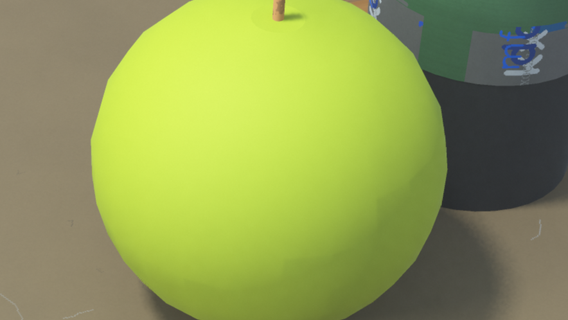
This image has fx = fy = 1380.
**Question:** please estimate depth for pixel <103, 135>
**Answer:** About 12in.

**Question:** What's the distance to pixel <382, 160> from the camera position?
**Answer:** About 11in.

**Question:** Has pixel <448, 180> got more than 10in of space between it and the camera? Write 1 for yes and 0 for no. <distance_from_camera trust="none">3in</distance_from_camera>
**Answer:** 1.

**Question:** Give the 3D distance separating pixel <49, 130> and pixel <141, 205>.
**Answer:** About 4in.

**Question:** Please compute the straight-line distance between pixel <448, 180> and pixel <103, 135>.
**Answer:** About 4in.

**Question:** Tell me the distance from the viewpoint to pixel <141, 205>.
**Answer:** About 11in.

